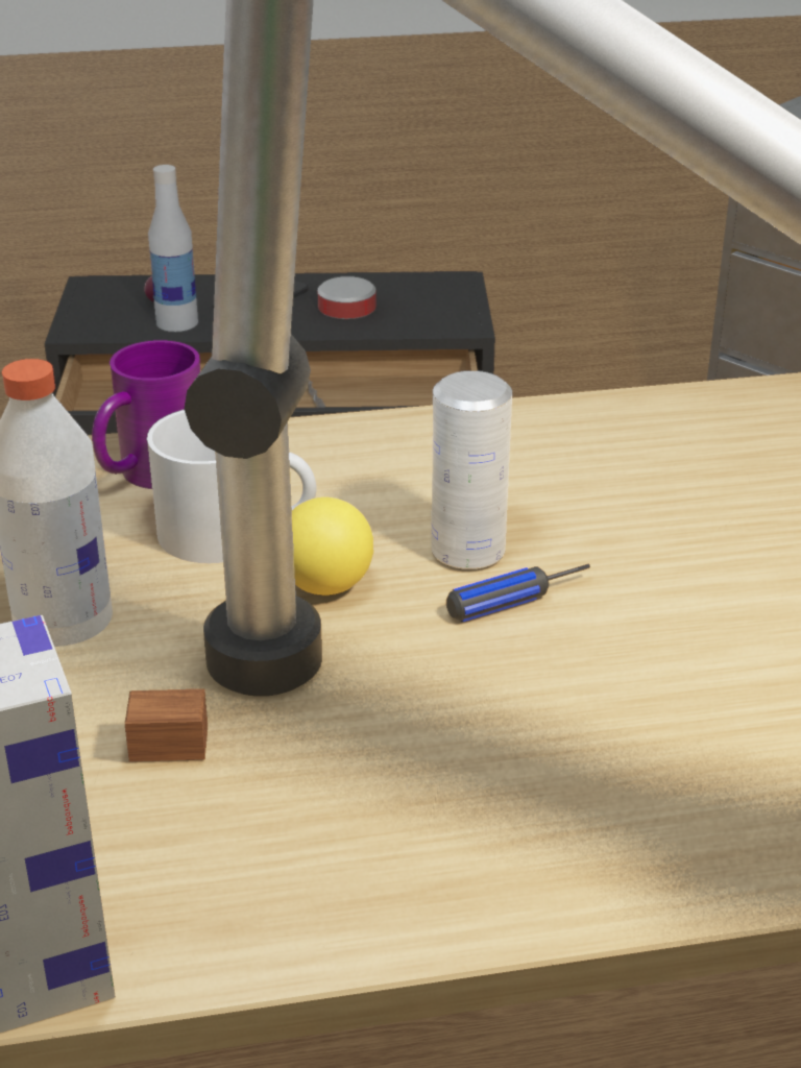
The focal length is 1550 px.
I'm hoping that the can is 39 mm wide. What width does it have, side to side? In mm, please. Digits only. 52
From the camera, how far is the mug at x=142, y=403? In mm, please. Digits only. 1148
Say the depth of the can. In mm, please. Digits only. 1046
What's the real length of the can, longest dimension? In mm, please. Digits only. 139
